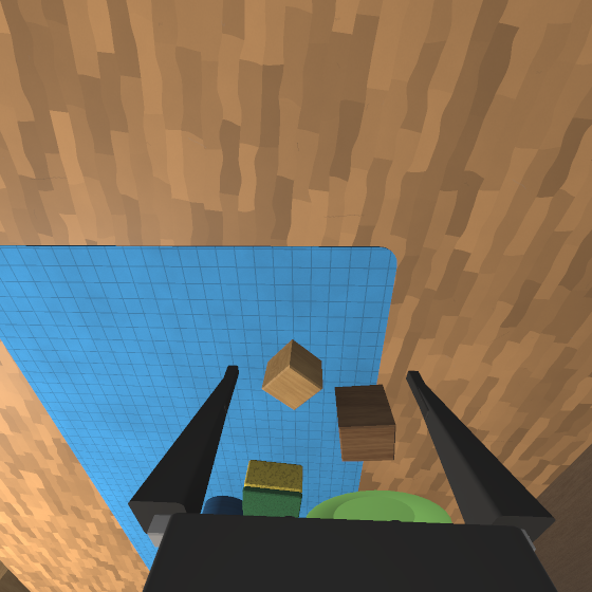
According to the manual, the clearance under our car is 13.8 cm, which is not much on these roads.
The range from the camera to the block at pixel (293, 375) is 19.7 cm.
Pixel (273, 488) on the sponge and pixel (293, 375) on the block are 17.4 cm apart.
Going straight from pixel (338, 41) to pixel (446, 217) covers 12.1 cm.
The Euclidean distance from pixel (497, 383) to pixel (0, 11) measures 43.3 cm.
